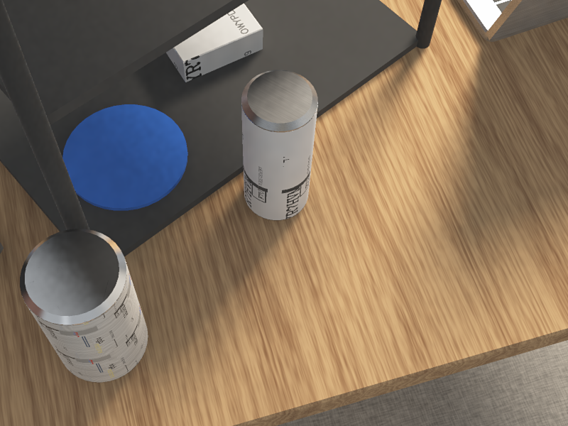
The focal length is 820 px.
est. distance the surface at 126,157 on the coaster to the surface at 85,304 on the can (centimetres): 20.8
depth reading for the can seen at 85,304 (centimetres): 50.1
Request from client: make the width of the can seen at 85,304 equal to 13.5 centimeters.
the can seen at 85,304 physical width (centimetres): 6.3
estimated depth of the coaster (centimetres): 68.2
